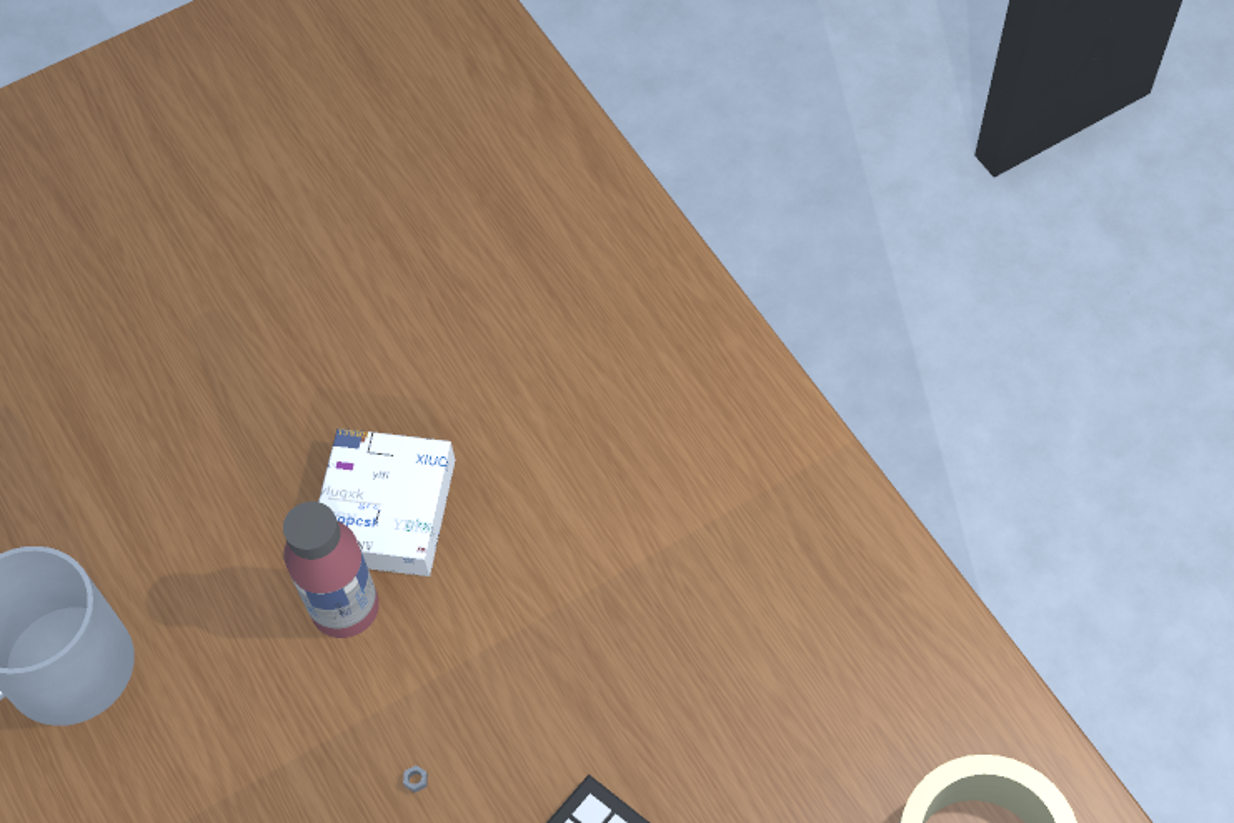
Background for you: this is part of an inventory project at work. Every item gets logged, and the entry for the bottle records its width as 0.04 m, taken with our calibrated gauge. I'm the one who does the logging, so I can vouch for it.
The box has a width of 0.08 m.
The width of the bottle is 0.04 m.
